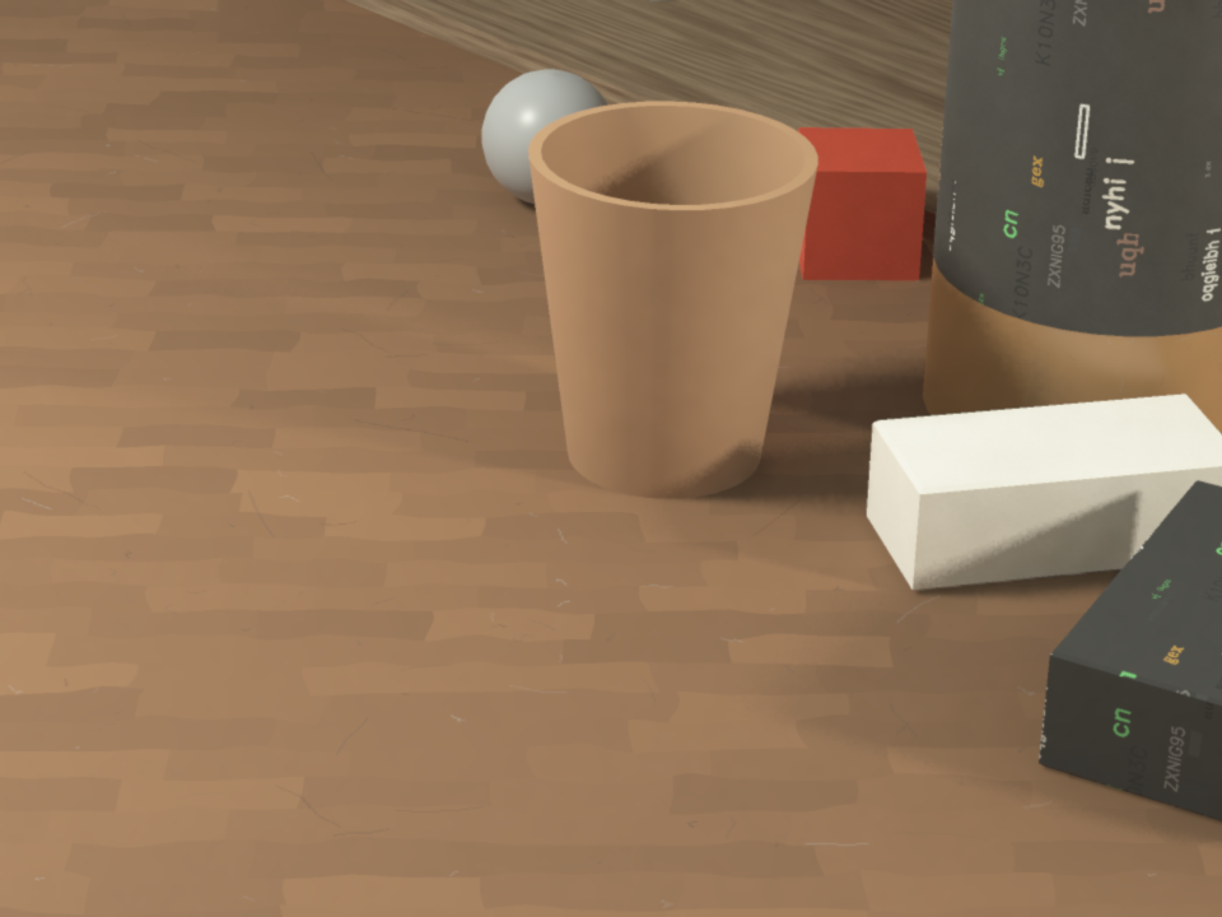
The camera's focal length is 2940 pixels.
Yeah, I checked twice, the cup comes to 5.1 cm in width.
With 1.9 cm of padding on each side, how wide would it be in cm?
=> 8.9 cm
